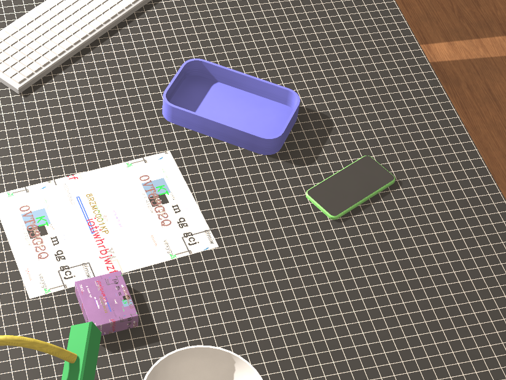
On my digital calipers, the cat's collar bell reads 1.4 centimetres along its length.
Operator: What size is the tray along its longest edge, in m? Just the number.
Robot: 0.22
